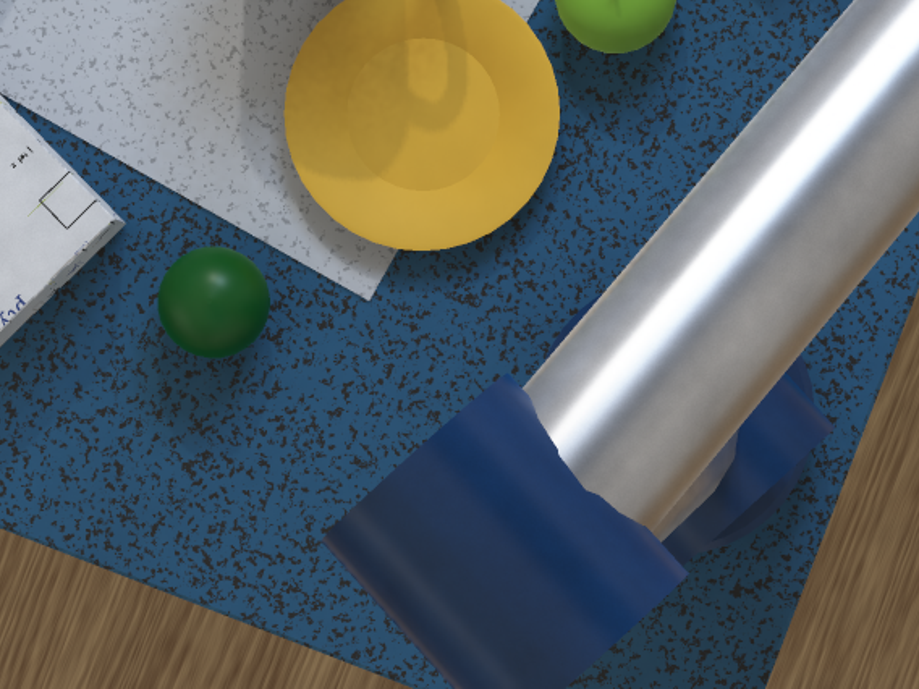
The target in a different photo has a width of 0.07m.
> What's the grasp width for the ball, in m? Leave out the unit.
0.06
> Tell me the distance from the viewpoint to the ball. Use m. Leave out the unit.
2.93
